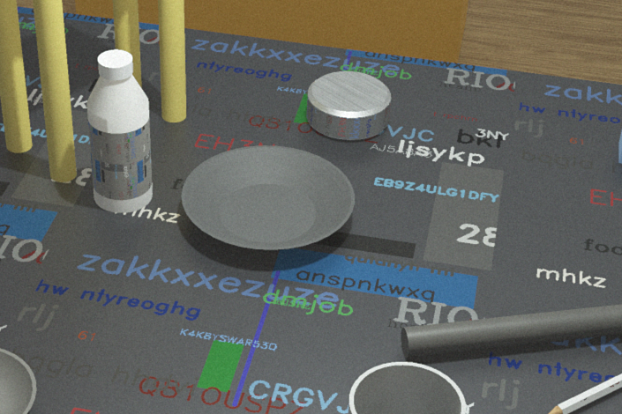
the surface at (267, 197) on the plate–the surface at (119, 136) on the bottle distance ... 15.8 cm
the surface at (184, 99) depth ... 133.4 cm
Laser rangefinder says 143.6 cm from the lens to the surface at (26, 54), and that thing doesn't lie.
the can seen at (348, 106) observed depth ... 131.4 cm
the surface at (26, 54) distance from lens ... 143.6 cm
